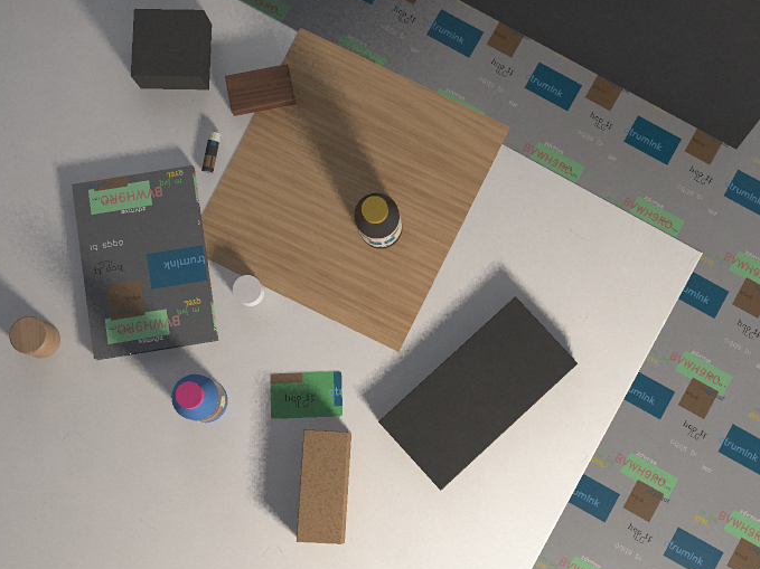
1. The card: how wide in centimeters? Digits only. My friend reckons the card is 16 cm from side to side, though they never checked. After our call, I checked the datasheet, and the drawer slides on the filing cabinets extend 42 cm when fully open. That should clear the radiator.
5
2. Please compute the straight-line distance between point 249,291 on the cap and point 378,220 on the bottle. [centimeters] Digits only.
20
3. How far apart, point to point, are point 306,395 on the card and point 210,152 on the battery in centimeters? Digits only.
32
